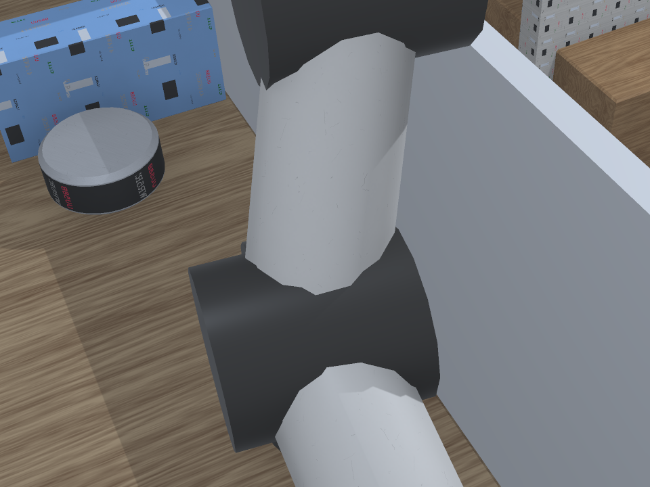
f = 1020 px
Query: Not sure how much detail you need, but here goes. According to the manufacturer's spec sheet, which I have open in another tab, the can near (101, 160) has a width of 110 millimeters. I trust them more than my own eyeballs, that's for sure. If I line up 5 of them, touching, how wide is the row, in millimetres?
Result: Going by the figure you gave, it's 550 mm.
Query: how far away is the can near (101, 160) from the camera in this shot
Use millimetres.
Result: The camera is 926 mm from the can near (101, 160).
